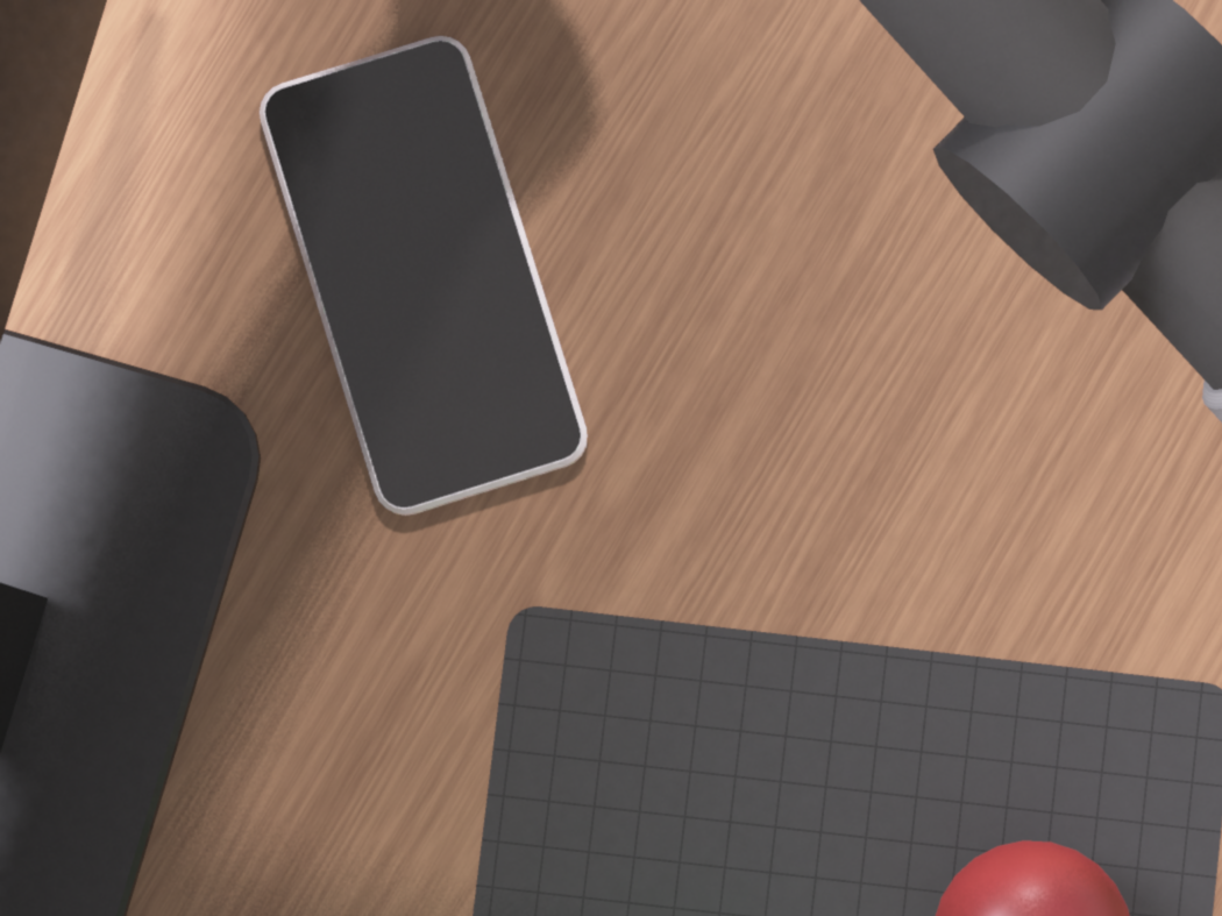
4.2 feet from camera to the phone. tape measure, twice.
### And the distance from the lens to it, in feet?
4.2 feet

